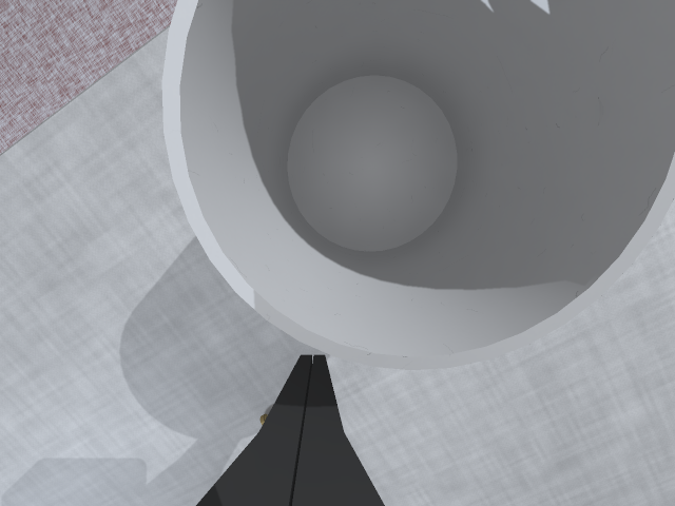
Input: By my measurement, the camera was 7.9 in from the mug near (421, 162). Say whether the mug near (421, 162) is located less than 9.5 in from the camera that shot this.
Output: yes
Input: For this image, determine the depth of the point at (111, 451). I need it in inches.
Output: 10.4 in
